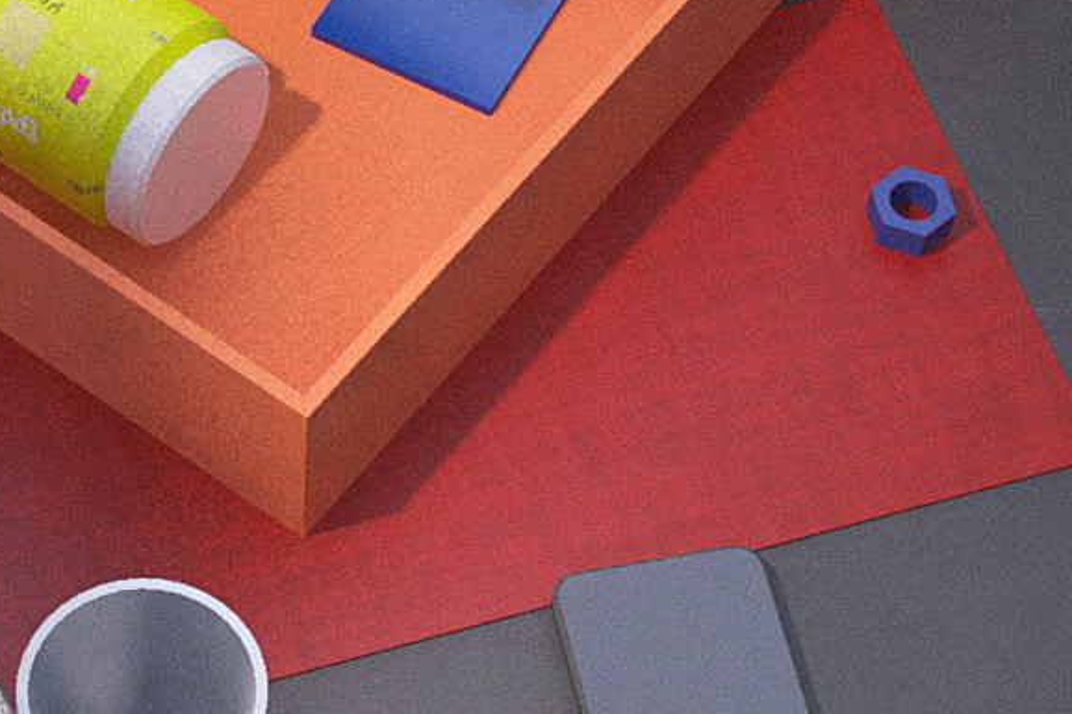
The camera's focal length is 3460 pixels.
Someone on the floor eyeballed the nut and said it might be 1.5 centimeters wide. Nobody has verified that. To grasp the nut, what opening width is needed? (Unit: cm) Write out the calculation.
Depth ≈ 117.5 cm
Opposite edges: (868, 199), (951, 224)
Span in the image = sqrt((951 - 868)^2 + (224 - 199)^2) = 87 px
Physical span = depth * span in the image / focal length = 117.5 * 87 / 3460 = 3.0 cm
